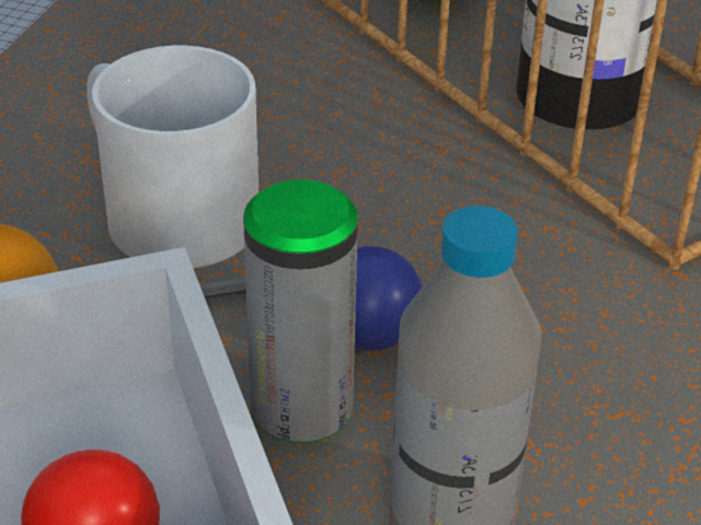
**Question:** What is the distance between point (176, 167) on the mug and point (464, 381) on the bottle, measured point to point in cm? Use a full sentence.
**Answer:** As the crow flies, point (176, 167) on the mug to point (464, 381) on the bottle is 26.3 centimeters.

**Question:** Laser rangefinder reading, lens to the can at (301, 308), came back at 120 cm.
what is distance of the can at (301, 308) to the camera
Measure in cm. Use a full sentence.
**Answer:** Along the camera's viewing axis, the can at (301, 308) is 120 centimeters out.

